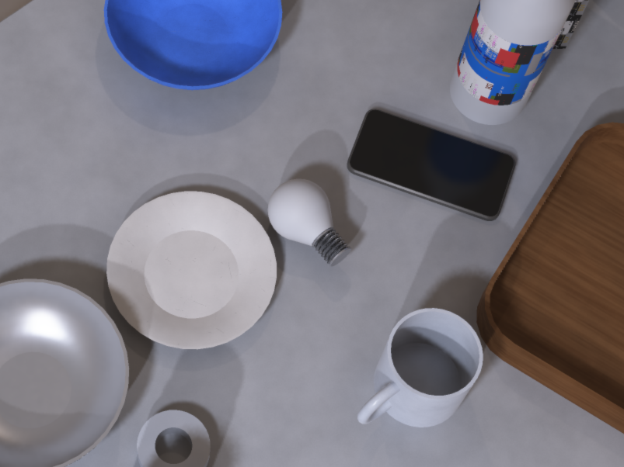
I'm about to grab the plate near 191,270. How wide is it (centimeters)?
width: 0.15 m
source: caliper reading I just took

15

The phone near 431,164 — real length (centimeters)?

14

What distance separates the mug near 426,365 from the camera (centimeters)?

124

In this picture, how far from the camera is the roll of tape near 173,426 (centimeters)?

120

